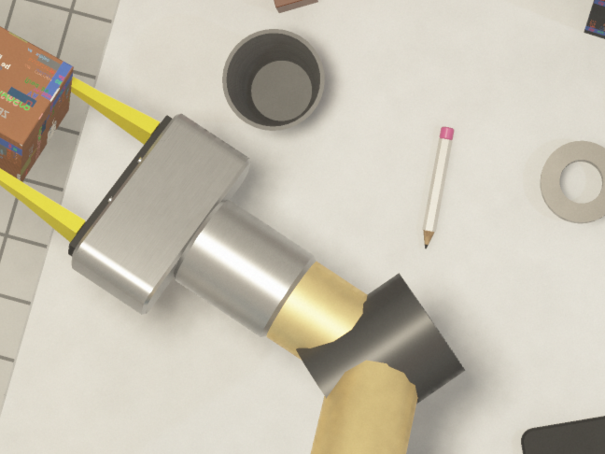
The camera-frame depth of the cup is 1.82 metres.
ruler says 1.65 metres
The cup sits 1.65 metres from the camera.
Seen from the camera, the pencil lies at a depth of 1.64 metres.
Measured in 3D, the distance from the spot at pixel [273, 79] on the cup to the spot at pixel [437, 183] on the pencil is 0.13 metres.
